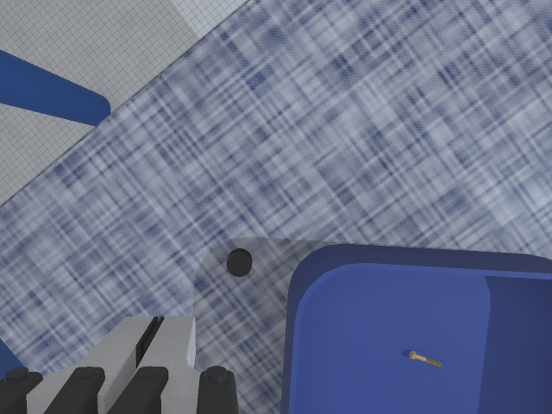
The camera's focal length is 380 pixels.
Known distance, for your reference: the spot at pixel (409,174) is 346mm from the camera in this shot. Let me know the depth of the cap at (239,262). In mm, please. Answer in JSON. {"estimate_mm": 332}
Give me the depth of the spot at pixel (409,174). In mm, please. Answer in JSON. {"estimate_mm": 346}
